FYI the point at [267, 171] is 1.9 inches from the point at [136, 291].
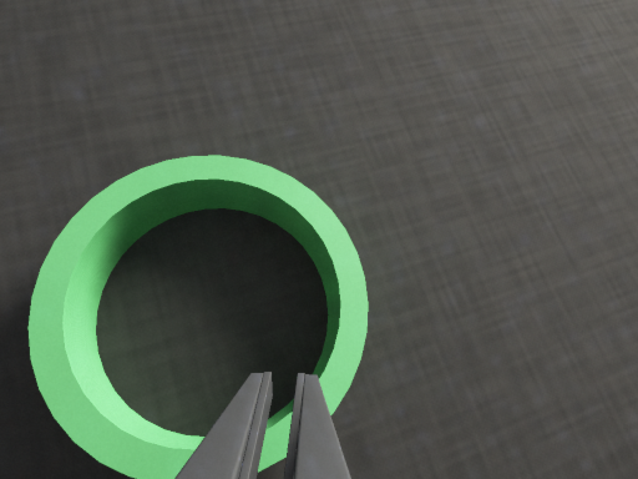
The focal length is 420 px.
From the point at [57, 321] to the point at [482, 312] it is 4.4 inches.
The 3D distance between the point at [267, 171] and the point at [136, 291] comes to 1.9 inches.
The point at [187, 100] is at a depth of 5.2 inches.
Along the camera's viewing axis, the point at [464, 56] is 6.1 inches out.
